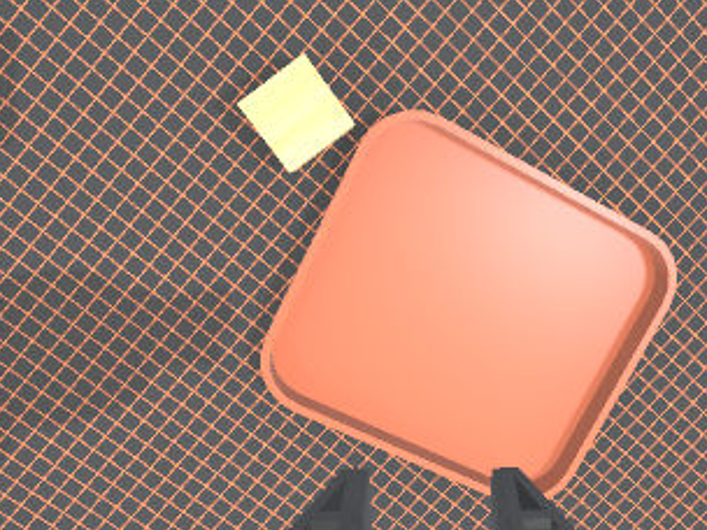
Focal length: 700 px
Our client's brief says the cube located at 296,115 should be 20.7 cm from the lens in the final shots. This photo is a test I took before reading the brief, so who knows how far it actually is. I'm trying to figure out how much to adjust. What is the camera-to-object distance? 26.8 cm
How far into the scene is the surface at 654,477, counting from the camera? 32.6 cm
